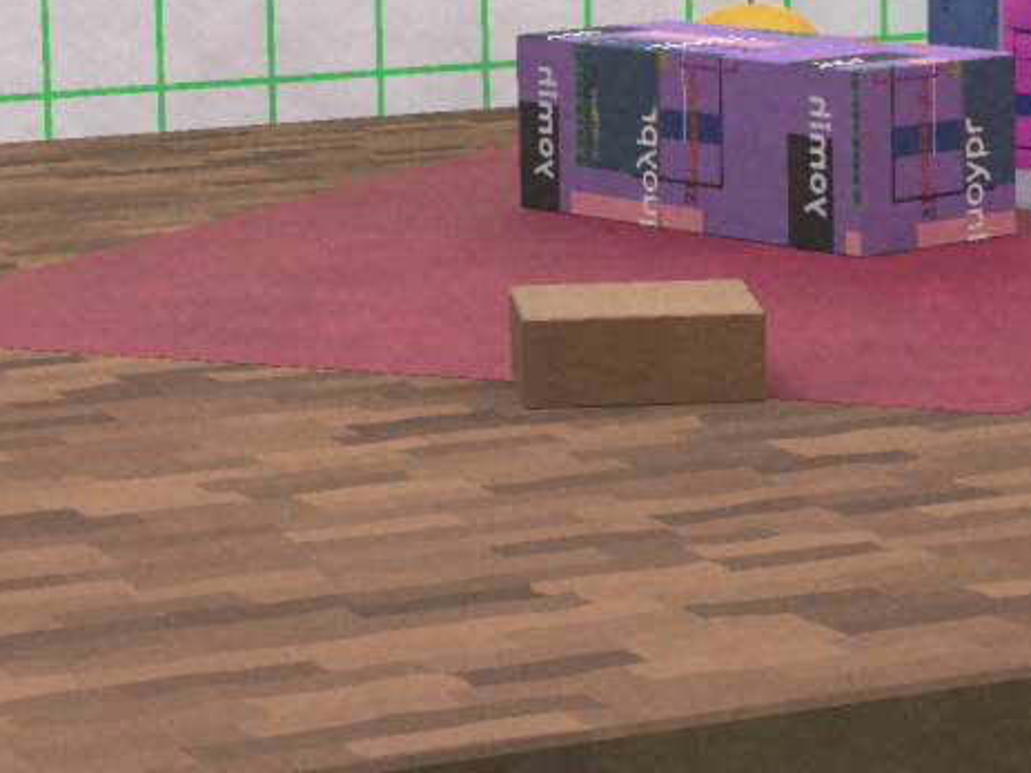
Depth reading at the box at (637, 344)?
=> 128cm
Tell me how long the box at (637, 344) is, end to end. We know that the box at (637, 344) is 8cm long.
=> 8cm
